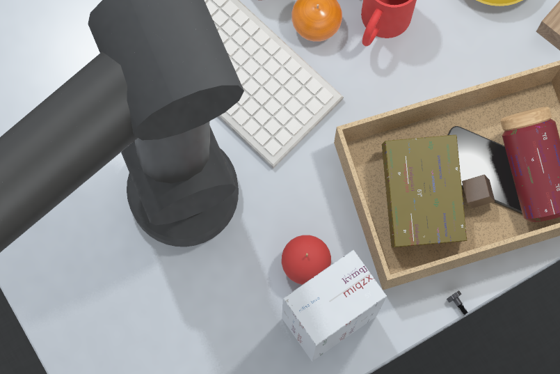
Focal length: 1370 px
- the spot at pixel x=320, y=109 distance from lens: 1.76 m
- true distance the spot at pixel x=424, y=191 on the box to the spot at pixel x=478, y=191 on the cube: 0.07 m
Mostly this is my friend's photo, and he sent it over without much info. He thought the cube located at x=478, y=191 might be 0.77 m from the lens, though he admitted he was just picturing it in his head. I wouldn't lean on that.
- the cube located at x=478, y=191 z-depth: 1.71 m
